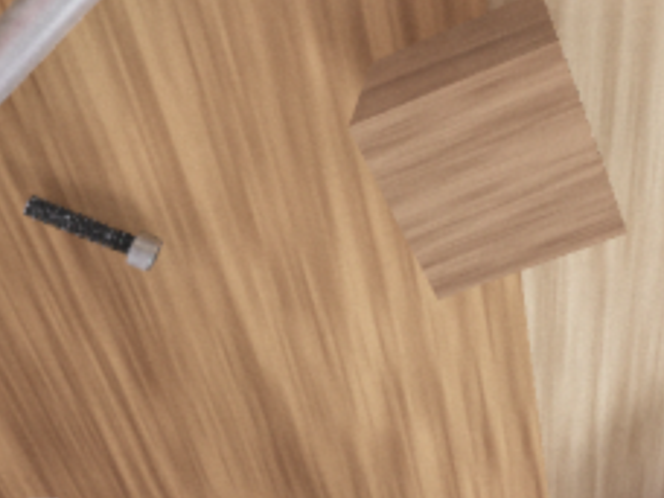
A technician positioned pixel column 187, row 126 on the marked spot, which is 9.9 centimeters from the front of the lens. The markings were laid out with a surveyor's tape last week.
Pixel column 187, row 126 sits 9.9 centimeters from the camera.
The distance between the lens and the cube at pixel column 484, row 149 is 7.4 centimeters.
